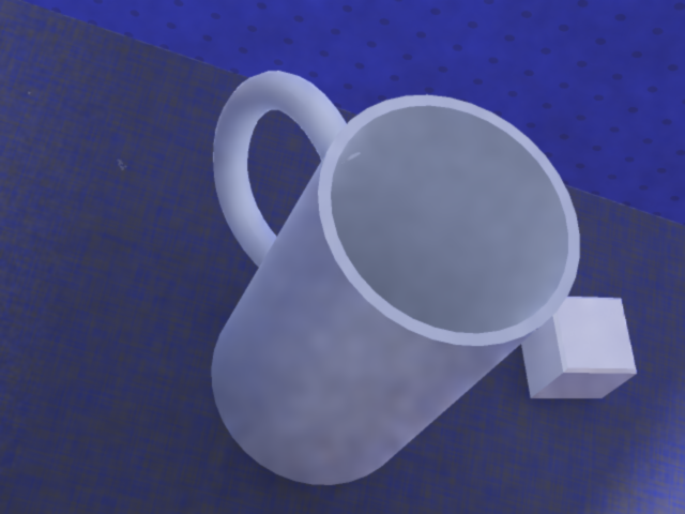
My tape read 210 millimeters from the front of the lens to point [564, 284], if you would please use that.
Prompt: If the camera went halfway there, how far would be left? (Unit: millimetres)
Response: 105

